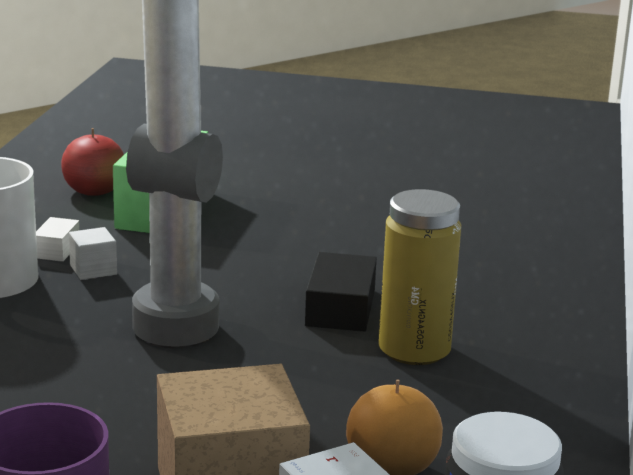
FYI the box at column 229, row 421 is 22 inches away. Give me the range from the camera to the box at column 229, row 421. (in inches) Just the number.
22

